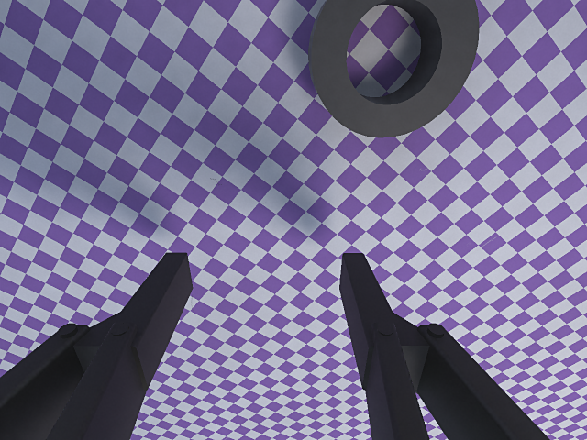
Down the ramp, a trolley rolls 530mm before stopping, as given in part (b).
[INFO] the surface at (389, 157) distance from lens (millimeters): 142
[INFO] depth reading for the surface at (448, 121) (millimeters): 135
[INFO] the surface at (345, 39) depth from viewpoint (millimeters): 103
